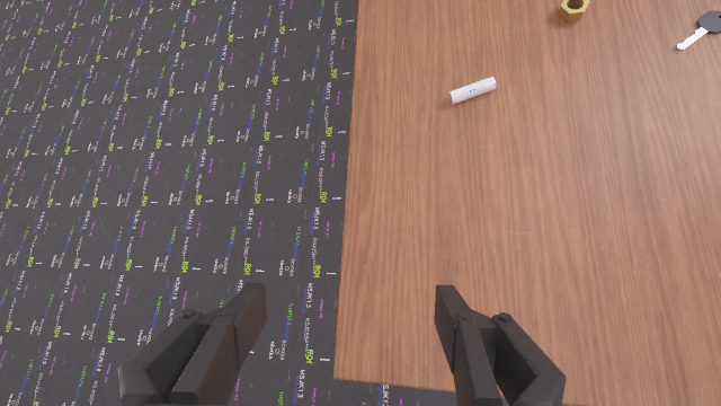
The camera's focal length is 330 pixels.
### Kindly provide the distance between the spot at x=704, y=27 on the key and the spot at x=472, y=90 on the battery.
Measured point to point, the spot at x=704, y=27 on the key and the spot at x=472, y=90 on the battery are 23.8 centimetres apart.

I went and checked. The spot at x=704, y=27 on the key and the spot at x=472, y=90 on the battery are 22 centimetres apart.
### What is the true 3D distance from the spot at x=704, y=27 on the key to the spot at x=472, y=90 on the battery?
Between the spot at x=704, y=27 on the key and the spot at x=472, y=90 on the battery, the distance is 22 centimetres.

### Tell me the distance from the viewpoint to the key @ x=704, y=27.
In camera coordinates, the key @ x=704, y=27 has a depth of 31.3 centimetres.

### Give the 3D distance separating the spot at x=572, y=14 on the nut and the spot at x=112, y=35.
The Euclidean distance from the spot at x=572, y=14 on the nut to the spot at x=112, y=35 measures 192.8 centimetres.

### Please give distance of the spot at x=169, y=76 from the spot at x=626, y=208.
From the spot at x=169, y=76 to the spot at x=626, y=208 it is 158.9 centimetres.

